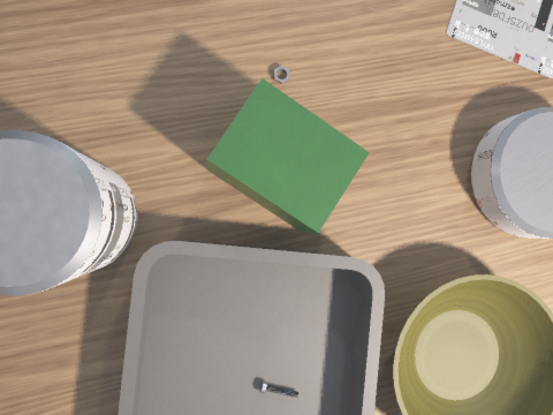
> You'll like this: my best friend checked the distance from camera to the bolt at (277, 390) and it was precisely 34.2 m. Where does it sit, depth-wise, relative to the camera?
It looks closer to 34.2 centimetres, so I'd double-check that 34.2 m.
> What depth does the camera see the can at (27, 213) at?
21.9 centimetres
